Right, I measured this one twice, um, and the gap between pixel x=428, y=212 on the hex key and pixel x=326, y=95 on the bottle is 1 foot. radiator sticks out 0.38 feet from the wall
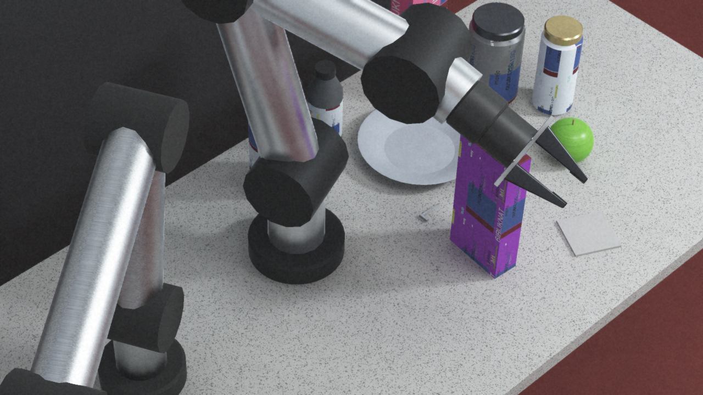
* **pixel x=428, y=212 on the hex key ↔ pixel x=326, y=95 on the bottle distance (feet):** 1
